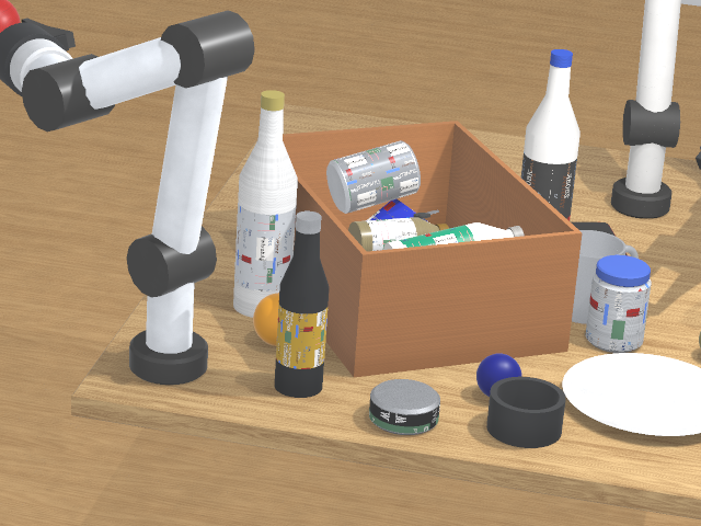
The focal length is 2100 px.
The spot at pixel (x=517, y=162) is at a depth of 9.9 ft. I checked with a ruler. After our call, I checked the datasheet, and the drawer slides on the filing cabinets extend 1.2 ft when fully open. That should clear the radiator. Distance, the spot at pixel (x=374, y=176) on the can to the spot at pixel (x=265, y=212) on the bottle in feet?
0.5 ft.
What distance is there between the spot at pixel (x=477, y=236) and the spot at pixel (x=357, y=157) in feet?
0.7 ft.
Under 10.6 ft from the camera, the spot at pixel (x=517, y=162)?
Yes.
